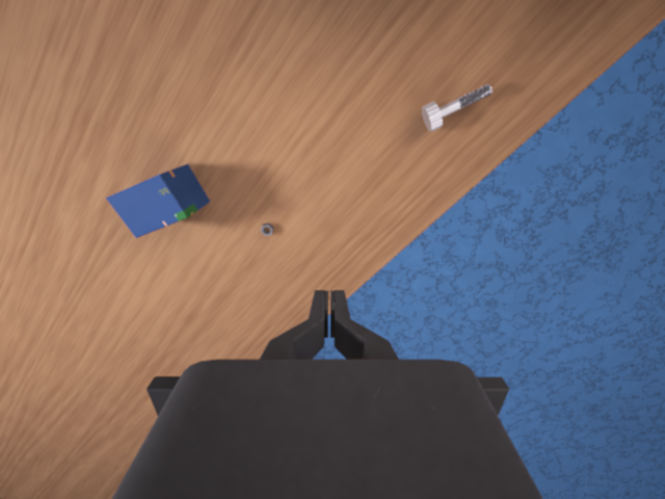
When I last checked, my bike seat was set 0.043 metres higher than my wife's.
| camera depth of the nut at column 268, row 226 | 0.32 metres |
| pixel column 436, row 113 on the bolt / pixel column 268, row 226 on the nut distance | 0.2 metres |
